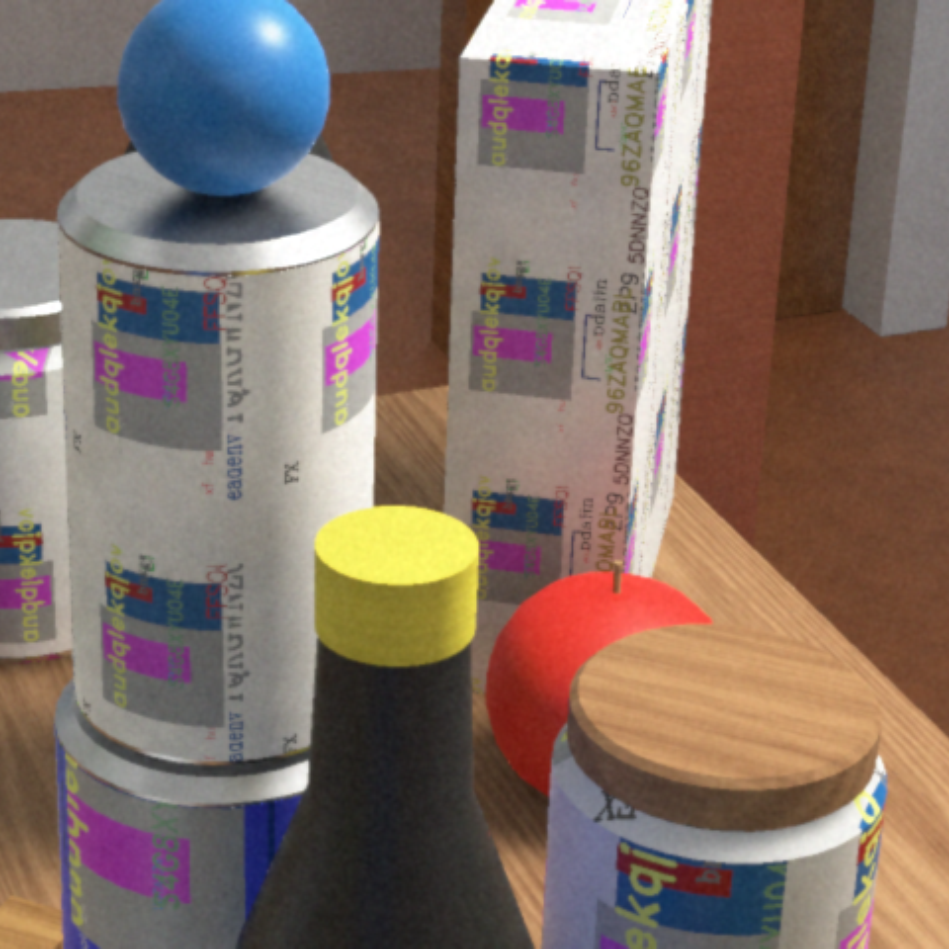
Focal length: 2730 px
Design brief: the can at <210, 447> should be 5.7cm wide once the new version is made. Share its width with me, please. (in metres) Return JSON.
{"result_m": 0.064}

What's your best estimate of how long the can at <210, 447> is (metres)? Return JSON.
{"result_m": 0.123}

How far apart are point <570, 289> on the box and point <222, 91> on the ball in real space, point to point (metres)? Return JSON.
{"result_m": 0.309}

